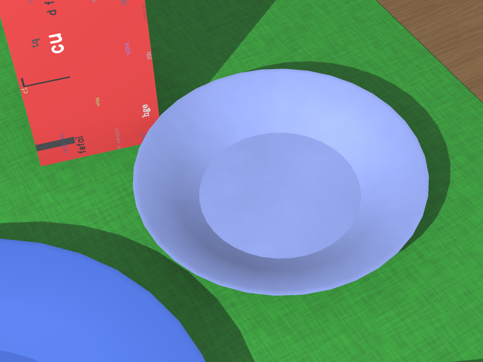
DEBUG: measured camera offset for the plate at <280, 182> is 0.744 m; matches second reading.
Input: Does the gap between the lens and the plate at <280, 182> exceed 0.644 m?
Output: yes
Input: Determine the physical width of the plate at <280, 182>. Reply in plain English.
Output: 0.212 m
